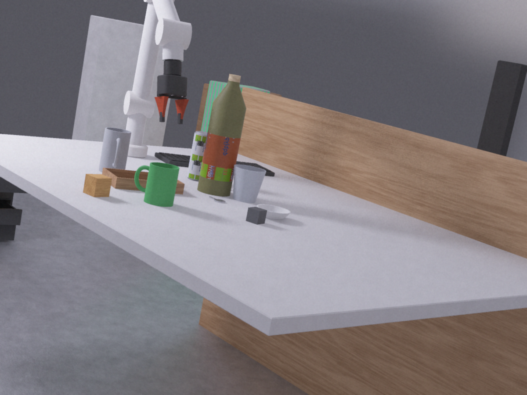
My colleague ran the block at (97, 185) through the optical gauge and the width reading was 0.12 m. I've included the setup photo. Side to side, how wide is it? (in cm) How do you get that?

Real size = 12.0 cm (as stated)
So the width is 12.0 cm.
